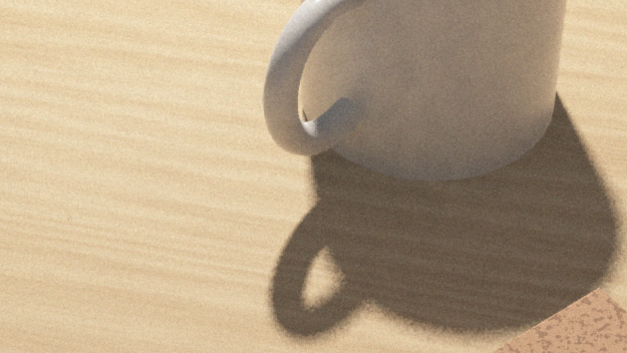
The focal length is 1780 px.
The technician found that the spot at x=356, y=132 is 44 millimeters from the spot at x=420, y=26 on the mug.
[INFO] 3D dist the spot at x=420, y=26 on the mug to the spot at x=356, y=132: 44 millimeters
